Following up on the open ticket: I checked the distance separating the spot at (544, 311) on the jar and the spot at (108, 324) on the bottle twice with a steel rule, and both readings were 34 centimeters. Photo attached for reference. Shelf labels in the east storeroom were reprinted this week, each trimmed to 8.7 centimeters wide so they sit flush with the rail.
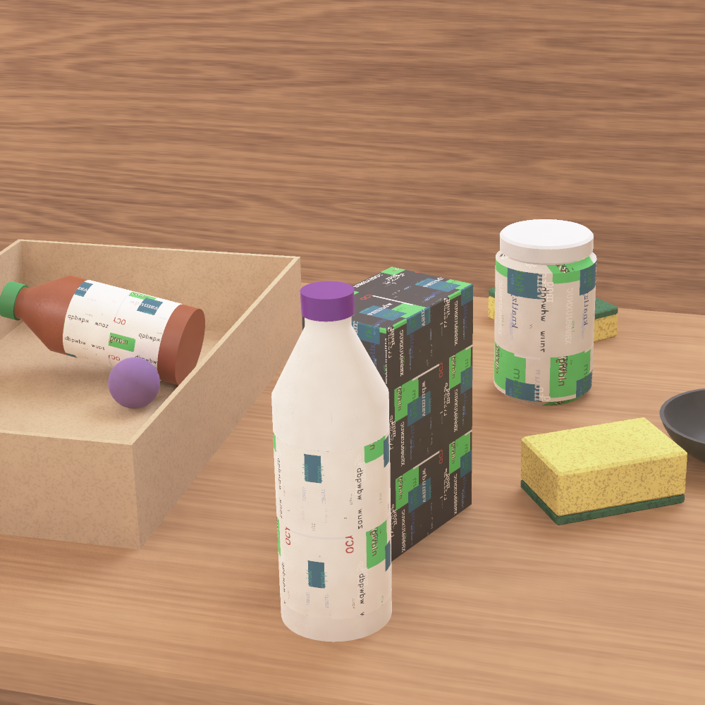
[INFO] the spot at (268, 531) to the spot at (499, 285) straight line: 28.9 centimeters
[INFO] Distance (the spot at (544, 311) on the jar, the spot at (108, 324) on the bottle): 34 centimeters
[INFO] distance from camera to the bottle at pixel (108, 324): 124.2 centimeters
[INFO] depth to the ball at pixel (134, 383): 120.6 centimeters
